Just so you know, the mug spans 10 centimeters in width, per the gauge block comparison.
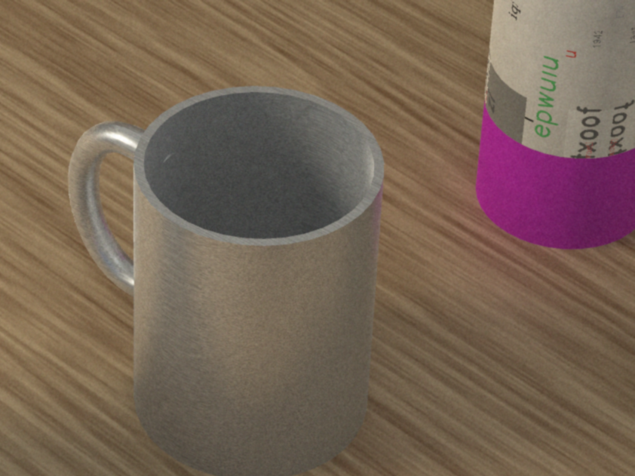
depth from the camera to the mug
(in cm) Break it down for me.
Real span = 10.0 cm (as stated)
Edge pixels: (134, 317), (378, 247)
Span in the image = √((378 − 134)² + (317 − 247)²) = 254 px
Focal length ≈ 2900 px
Depth = focal length × real span / span in the image = 2900 × 10.0 / 254 = 114.2 cm
